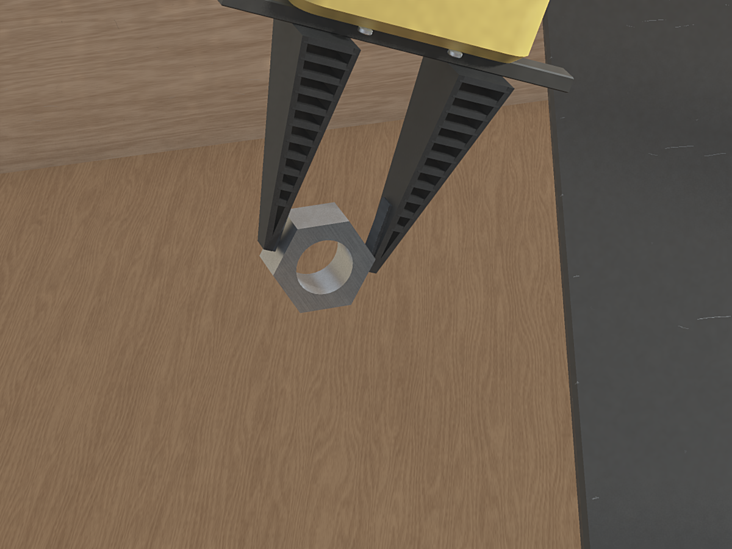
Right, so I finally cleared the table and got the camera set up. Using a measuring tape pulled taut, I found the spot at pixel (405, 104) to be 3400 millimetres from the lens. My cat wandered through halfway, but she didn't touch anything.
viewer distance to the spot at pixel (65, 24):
3257 millimetres
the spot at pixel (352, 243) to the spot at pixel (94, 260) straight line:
2089 millimetres
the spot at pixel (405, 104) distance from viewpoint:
3400 millimetres
